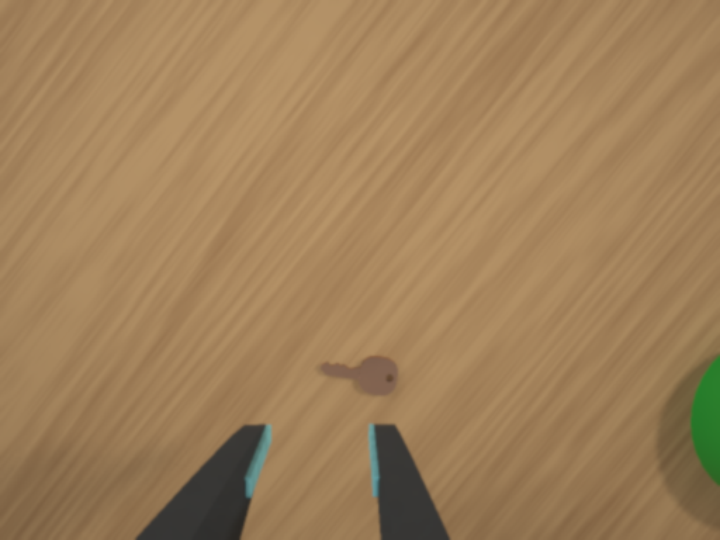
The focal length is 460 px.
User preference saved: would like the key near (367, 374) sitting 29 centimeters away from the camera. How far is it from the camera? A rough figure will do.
It's 23 centimeters away.
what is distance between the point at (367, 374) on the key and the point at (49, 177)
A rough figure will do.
Looks like 19 centimeters.
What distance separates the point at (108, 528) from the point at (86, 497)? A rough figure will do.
Approximately 2 centimeters.
